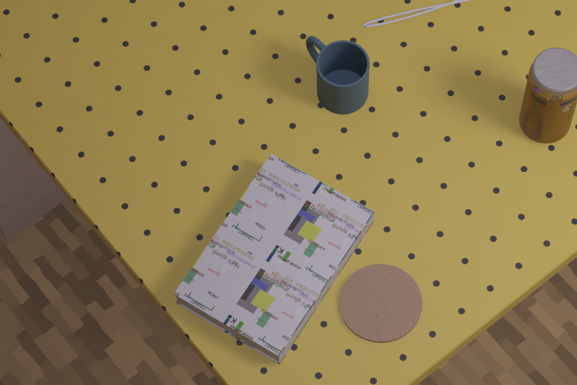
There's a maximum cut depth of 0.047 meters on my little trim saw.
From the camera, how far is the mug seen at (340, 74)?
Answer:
2.23 meters
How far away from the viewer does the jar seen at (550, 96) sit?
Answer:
2.07 meters
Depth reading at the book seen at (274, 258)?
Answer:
2.1 meters
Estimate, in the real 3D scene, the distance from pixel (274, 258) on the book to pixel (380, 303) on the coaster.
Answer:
0.14 meters
